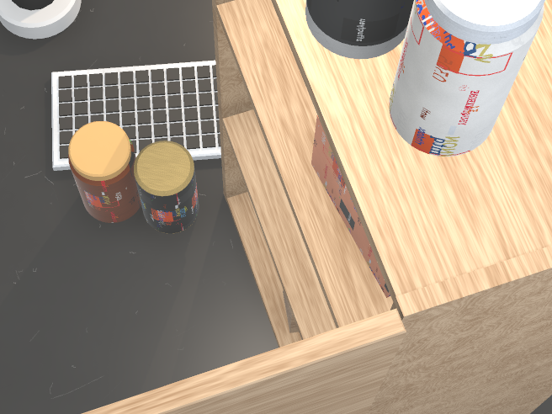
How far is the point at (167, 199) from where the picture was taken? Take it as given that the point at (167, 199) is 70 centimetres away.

70 centimetres

